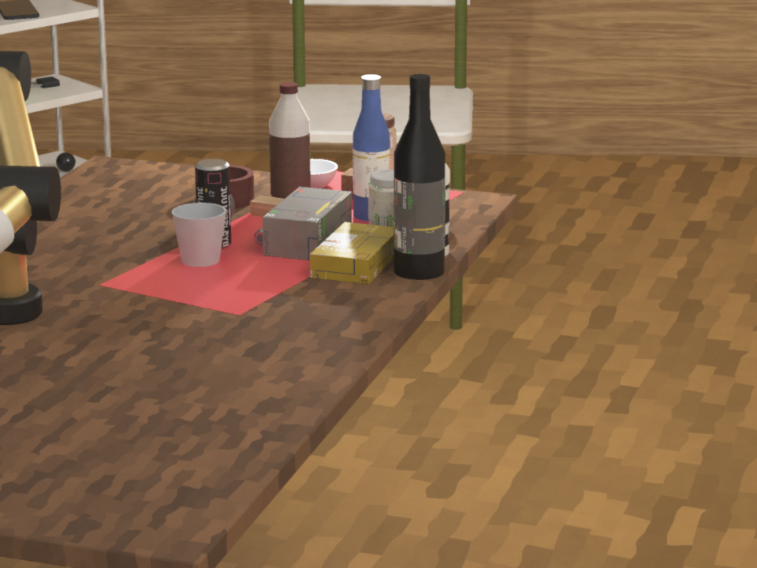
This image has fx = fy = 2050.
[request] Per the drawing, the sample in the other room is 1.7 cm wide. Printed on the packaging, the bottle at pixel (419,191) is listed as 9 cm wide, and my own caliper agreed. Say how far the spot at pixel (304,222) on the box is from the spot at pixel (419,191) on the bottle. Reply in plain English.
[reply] Straight-line distance, the spot at pixel (304,222) on the box to the spot at pixel (419,191) on the bottle: 25 cm.
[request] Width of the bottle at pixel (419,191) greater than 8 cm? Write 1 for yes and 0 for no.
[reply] 1
